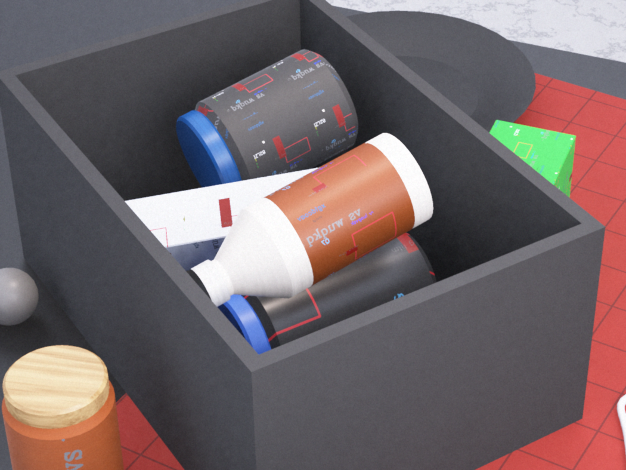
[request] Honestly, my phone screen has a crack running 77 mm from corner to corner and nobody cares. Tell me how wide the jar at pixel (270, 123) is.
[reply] 76 mm
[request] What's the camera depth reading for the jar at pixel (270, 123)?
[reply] 1160 mm
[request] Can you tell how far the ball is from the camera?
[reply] 1178 mm
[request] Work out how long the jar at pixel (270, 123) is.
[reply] 130 mm
